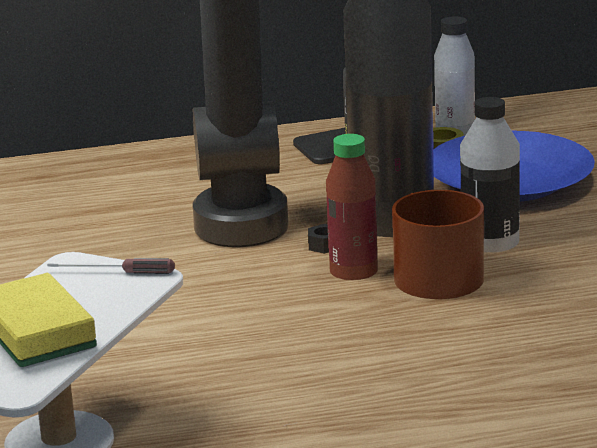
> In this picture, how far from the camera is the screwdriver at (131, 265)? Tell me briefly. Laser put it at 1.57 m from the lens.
1.57 m from the camera.
